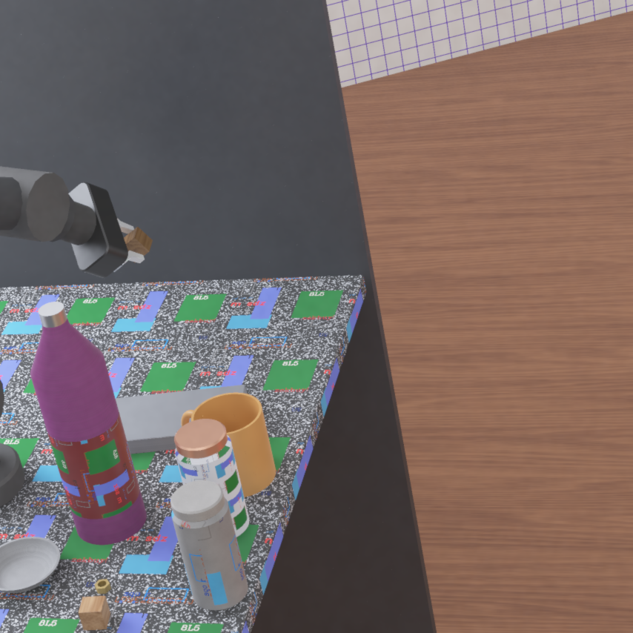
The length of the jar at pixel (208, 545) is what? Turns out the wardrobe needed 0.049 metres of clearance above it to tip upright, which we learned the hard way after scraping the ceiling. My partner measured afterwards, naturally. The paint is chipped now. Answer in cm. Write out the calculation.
Distance ≈ 202.6 cm
Edge pixels: (192, 481), (224, 608)
Apparent size = sqrt((224 - 192)^2 + (608 - 481)^2) = 131 px
Focal length ≈ 1830 px
True size = distance * apparent size / focal length = 202.6 * 131 / 1830 = 14.5 cm
